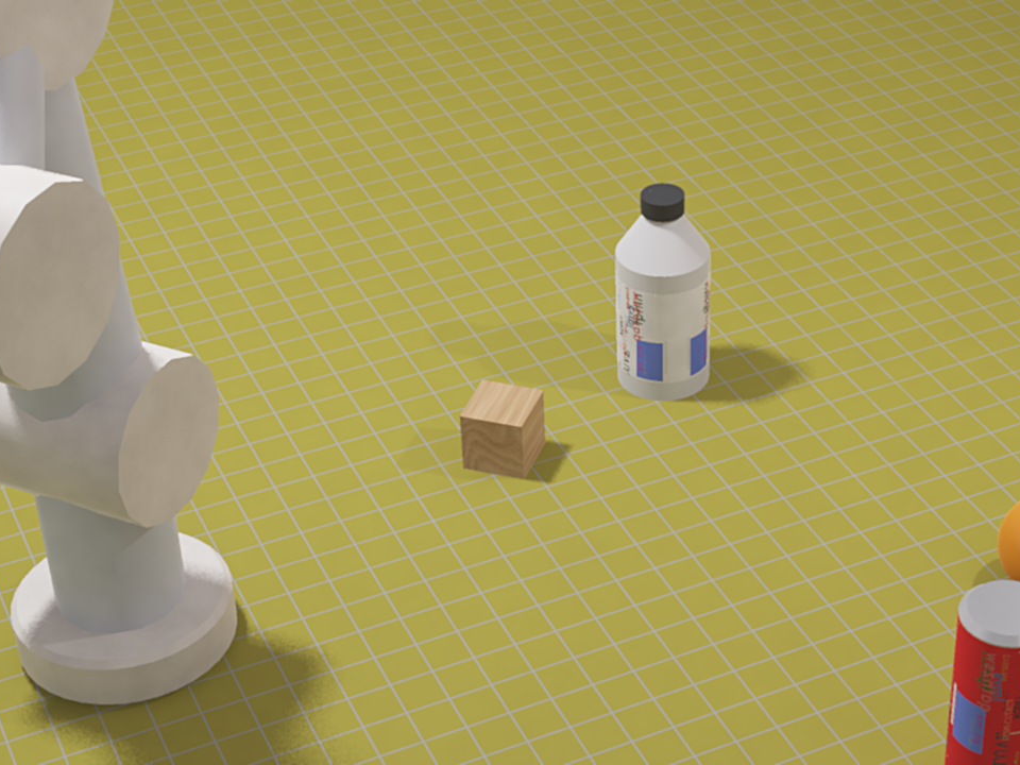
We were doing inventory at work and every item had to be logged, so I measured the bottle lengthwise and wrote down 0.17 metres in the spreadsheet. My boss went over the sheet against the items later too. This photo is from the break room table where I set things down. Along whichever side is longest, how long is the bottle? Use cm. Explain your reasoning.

Physical span = 17.0 cm, as given
There's nothing to calculate: the length is 17.0 cm.
